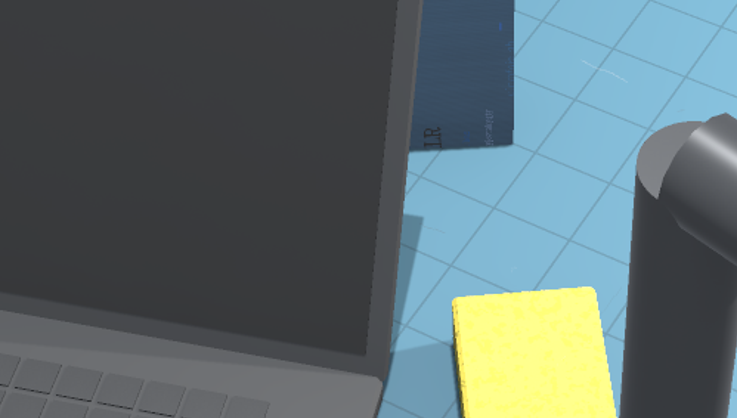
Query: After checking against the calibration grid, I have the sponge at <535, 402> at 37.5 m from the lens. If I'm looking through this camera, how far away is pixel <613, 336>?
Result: About 39.9 inches
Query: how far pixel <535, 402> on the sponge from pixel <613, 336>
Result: About 3 inches
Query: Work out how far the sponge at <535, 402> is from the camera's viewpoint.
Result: I think there's been a mix-up: it looks like 37.5 inches, not 37.5 m.
